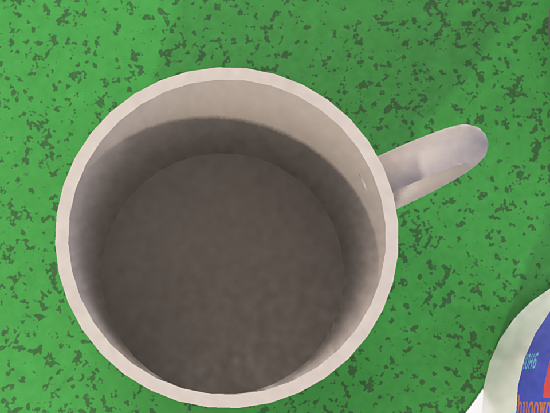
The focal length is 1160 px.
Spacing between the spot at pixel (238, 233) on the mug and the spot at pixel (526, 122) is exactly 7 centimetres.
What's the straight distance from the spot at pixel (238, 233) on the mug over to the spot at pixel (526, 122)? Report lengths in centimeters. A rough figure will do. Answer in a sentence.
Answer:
The distance from the spot at pixel (238, 233) on the mug to the spot at pixel (526, 122) is 7 centimetres.
